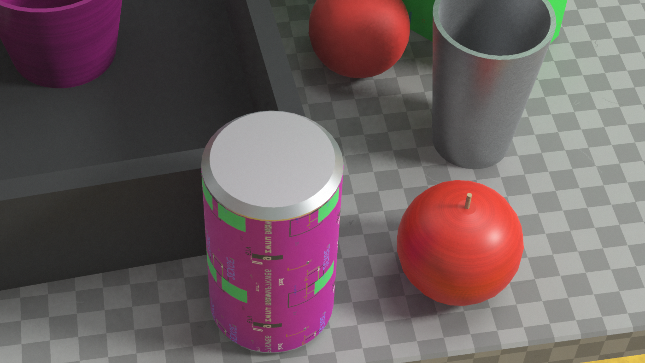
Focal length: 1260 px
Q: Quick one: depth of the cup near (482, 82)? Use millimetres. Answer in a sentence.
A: The camera is 670 mm from the cup near (482, 82).
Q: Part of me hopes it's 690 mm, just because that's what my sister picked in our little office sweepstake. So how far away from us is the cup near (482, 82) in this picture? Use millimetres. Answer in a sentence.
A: It's 670 mm away.
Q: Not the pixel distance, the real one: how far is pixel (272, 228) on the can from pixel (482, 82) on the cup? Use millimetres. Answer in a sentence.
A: It's about 167 mm.
